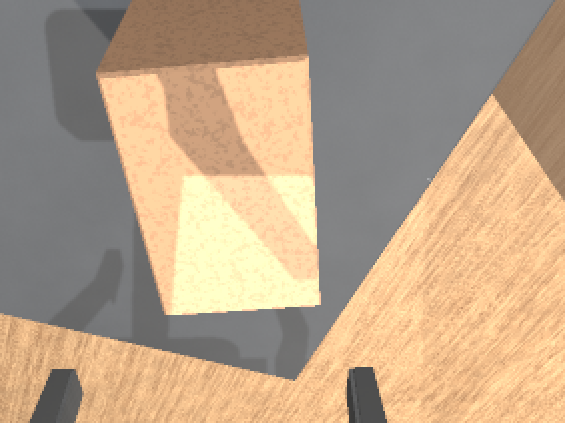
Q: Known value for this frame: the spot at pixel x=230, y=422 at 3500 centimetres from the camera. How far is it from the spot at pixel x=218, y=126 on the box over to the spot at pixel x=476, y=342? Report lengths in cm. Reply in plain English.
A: Just about 179.7 centimetres.
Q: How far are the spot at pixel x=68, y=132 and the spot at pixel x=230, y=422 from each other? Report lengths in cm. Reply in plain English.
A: About 193 centimetres apart.
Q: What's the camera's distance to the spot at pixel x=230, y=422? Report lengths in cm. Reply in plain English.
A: About 199.7 centimetres, going by the photo. Is 3500 centimetres a typo?
